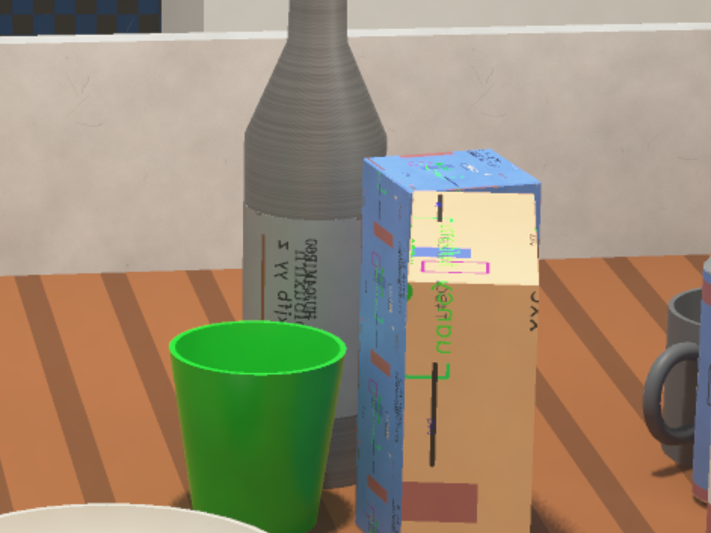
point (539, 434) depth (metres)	2.1
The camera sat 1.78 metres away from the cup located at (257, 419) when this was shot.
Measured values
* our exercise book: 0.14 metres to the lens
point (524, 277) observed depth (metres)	1.58
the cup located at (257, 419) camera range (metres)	1.78
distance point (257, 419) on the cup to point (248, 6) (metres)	1.9
